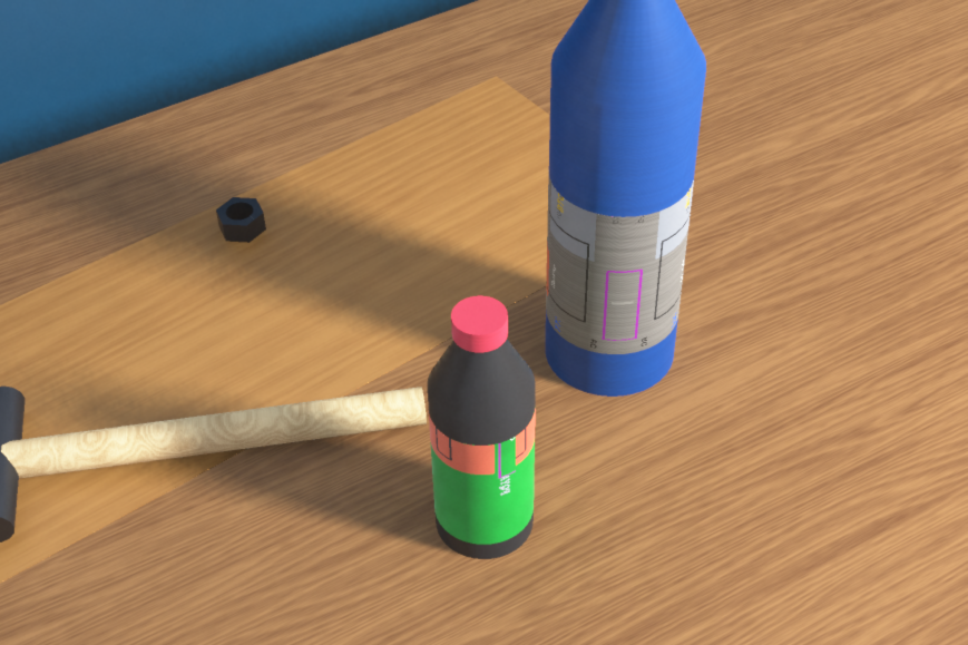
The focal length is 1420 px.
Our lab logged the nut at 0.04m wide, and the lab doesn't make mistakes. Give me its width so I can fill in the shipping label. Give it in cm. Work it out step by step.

True size = 4.0 cm, as given
Answer: 4.0 cm
